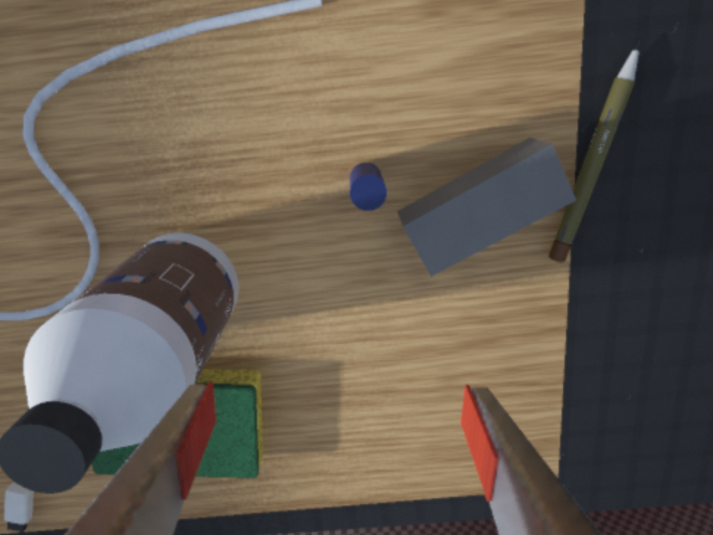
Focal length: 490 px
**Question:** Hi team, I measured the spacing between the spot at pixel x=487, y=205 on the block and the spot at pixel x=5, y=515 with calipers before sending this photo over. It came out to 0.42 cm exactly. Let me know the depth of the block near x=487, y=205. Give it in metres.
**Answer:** 0.27 meters.

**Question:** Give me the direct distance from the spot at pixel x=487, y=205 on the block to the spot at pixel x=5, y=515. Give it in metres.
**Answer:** I think there's been a mix-up: it looks like 0.42 meters, not 0.42 cm.

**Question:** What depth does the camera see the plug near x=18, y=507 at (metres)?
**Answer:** 0.37 meters.

